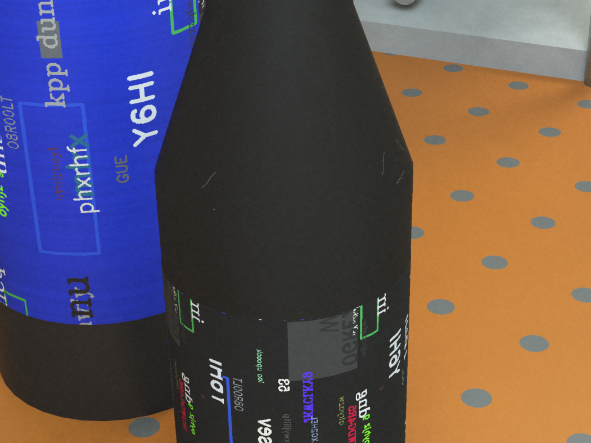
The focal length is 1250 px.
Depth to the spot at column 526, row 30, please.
~68.9cm
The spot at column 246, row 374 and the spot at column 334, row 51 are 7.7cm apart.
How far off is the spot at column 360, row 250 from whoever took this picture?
~27.3cm
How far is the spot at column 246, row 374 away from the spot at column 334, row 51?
7.7cm
